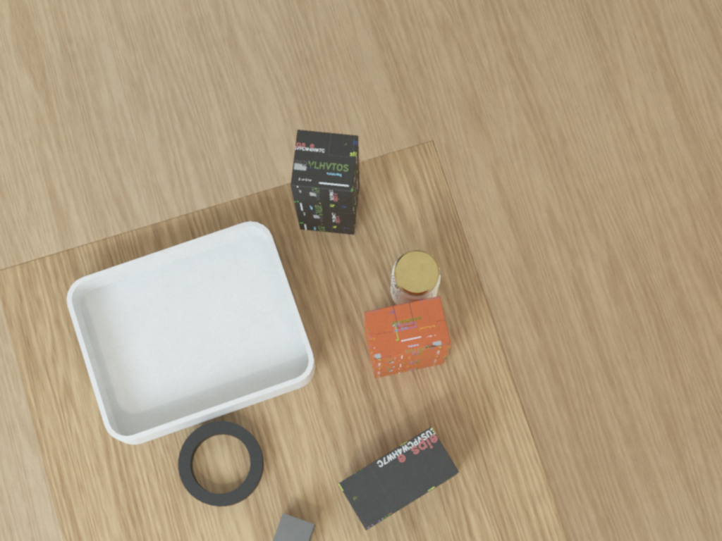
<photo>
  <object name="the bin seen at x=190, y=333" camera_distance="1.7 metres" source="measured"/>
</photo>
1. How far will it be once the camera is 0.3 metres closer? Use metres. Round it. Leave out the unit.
1.4
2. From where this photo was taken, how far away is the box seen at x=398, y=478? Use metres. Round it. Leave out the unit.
1.6
